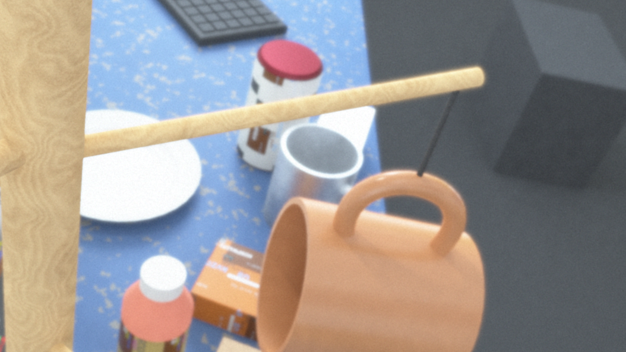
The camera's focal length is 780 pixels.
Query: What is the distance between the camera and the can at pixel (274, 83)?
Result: 73.2 cm
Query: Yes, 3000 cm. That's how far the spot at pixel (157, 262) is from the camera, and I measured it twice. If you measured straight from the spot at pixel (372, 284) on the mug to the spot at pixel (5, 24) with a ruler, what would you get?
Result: 18.6 cm
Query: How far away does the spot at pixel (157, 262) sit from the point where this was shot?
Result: That 3000 cm doesn't fit this picture. I'd estimate 53.4 cm.
